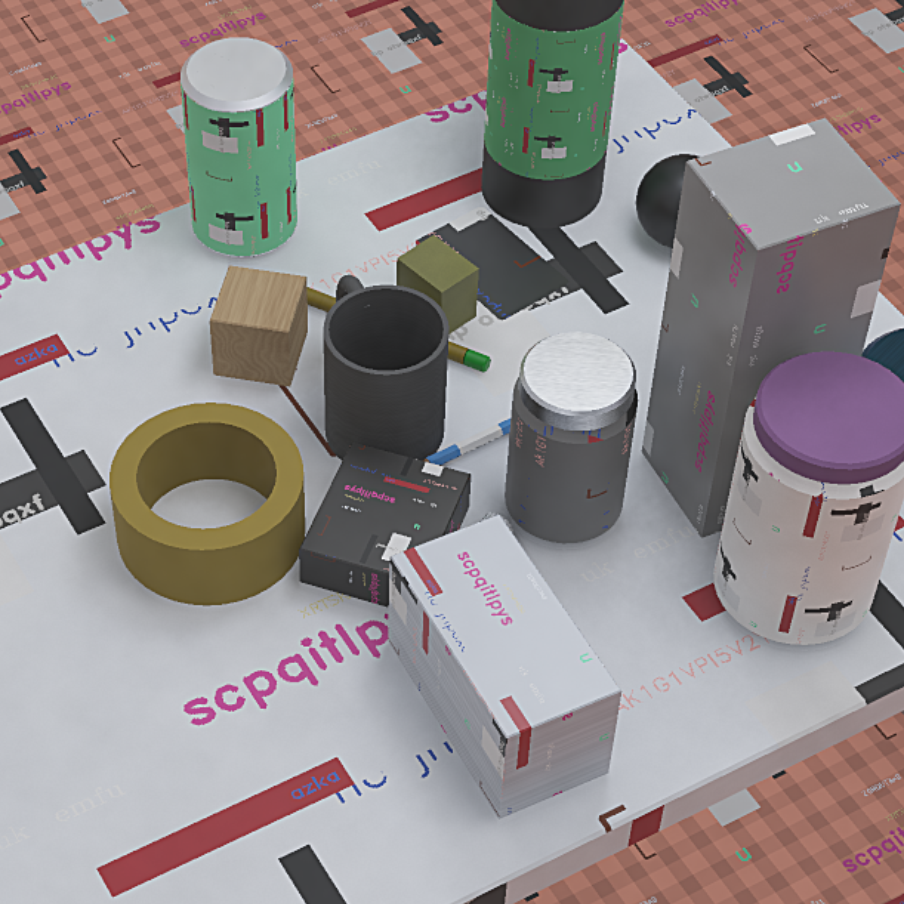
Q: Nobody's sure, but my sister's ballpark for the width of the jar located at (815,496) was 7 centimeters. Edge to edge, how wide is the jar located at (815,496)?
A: That'd be about 8.1 centimeters.
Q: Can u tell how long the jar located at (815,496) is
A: My estimate is 15.7 centimeters.
